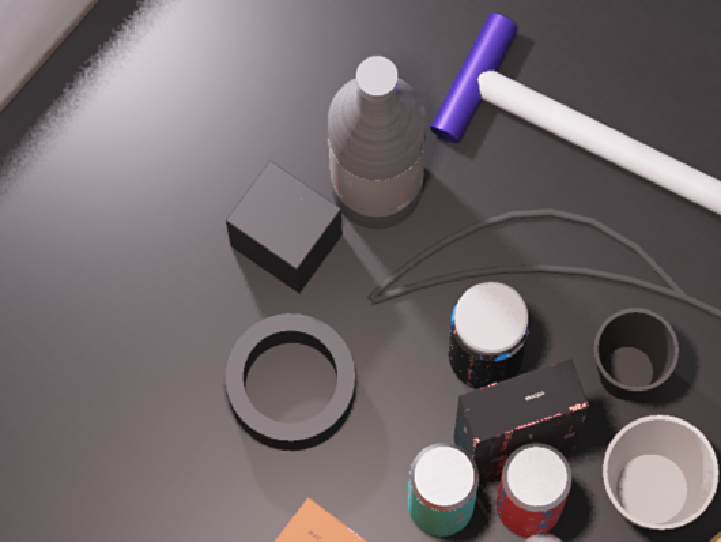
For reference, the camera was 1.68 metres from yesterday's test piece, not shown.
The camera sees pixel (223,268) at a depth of 2.51 metres.
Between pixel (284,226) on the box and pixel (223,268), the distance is 0.1 metres.
